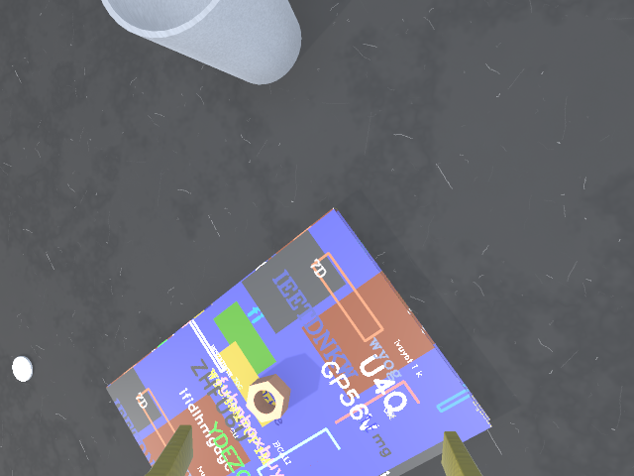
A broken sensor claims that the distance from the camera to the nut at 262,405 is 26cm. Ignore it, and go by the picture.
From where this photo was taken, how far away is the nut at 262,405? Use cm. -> 27.9 cm
